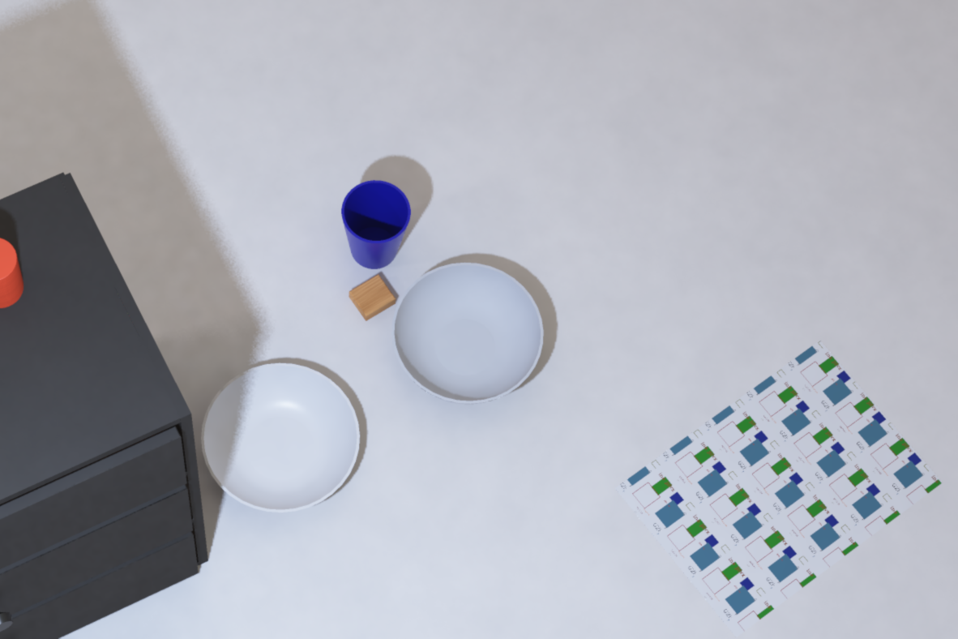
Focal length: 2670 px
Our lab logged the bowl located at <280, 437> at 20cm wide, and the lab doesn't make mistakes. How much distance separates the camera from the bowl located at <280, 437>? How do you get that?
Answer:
True span = 20.0 cm (as stated)
Edges: (226, 383), (334, 491)
Span in the image = sqrt((334 - 226)**2 + (491 - 383)**2) = 153 px
Depth = focal length * true span / span in the image = 2670 * 20.0 / 153 = 349.0 cm
